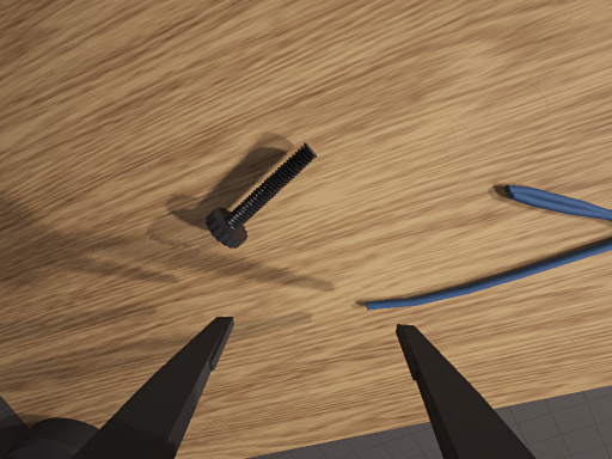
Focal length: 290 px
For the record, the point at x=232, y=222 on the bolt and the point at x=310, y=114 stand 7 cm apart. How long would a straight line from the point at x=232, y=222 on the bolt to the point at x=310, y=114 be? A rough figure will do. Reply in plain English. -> The answer is 7 cm.
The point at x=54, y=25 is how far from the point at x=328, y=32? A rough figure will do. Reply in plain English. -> I get 14 cm.
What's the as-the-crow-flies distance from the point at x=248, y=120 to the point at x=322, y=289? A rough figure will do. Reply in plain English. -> It comes to 11 cm.
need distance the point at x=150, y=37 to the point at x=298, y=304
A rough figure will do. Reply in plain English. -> Straight line: 17 cm.
